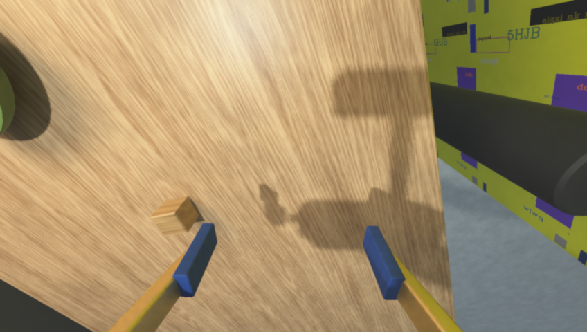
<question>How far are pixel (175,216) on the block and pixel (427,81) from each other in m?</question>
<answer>0.254 m.</answer>
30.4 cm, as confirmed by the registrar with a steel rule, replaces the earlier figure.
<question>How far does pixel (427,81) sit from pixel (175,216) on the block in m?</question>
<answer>0.304 m.</answer>
